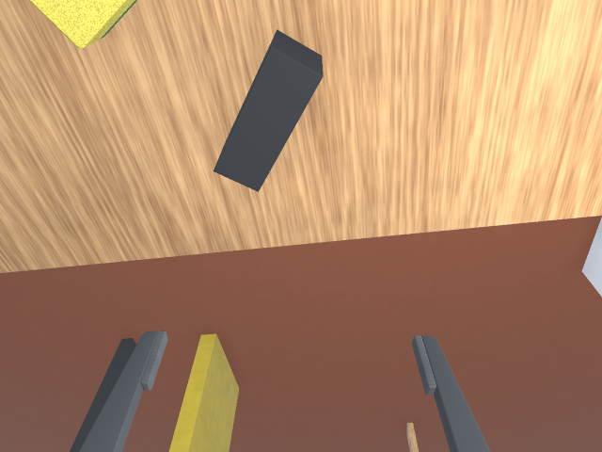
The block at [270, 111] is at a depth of 10.6 inches.
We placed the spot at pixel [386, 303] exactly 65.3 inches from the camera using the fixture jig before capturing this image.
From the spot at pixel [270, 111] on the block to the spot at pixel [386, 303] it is 58.3 inches.
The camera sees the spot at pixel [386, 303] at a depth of 65.3 inches.
